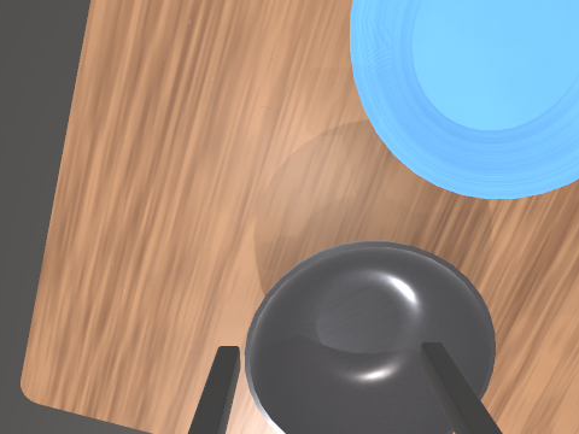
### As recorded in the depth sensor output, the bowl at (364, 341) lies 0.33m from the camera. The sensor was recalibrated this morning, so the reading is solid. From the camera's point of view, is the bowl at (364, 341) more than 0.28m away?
Yes.

